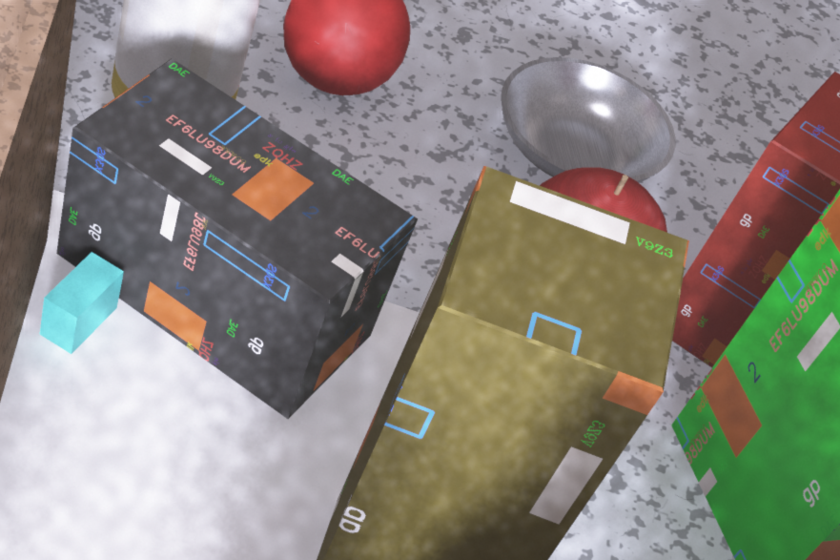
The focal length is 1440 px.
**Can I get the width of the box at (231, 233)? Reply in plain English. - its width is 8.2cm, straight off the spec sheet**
No need to estimate: it's 8.2cm.

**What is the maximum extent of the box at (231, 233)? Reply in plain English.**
12.8cm.

